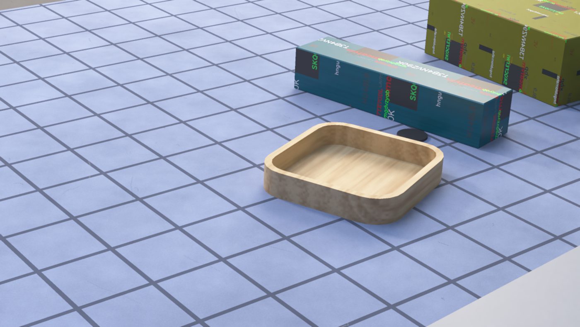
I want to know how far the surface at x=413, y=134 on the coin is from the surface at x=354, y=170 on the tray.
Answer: 0.089 m.
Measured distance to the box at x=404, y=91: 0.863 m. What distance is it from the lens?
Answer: 0.863 m.
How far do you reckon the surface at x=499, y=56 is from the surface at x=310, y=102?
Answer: 0.183 m.
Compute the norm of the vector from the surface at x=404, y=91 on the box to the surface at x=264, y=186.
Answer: 0.172 m.
